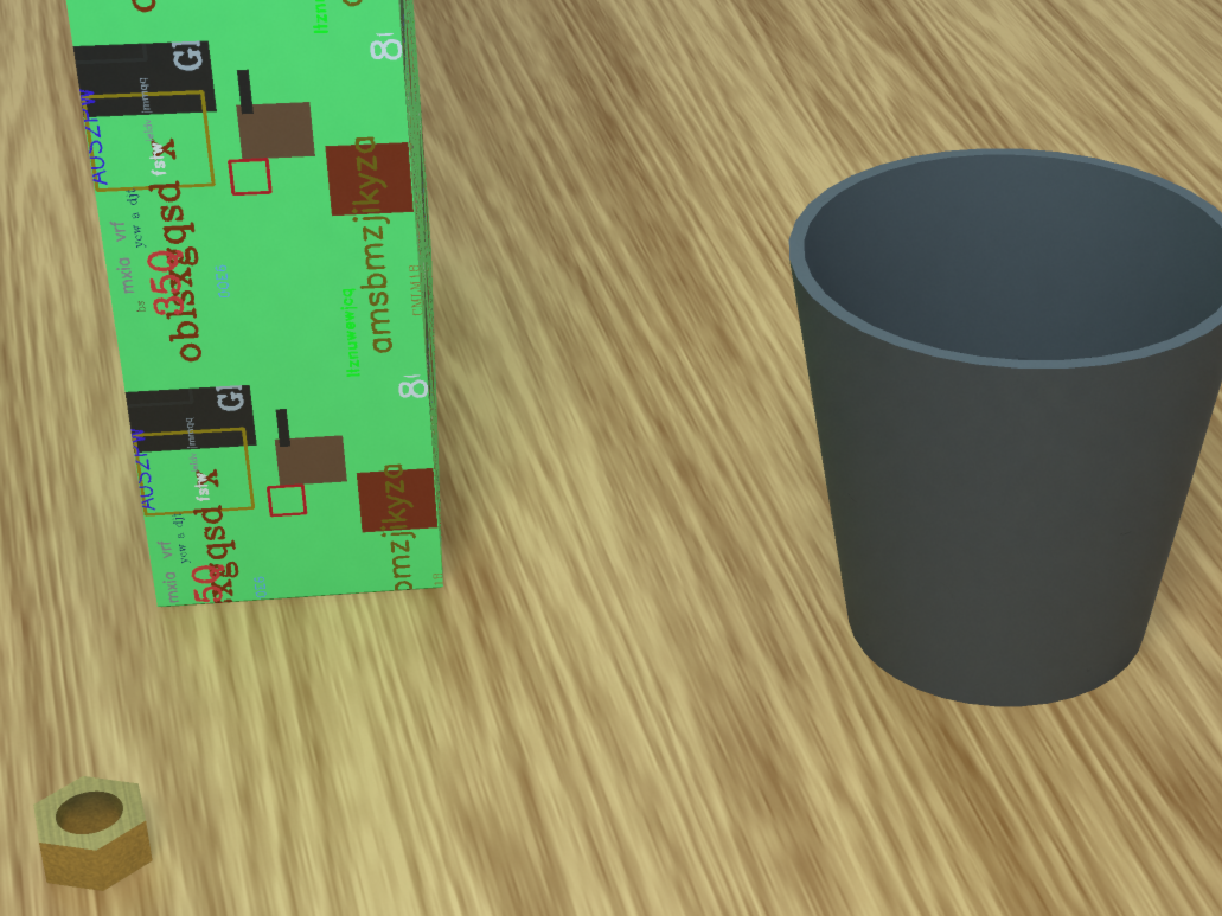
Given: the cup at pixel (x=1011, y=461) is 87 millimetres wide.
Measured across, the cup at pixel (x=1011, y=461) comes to 87 millimetres.
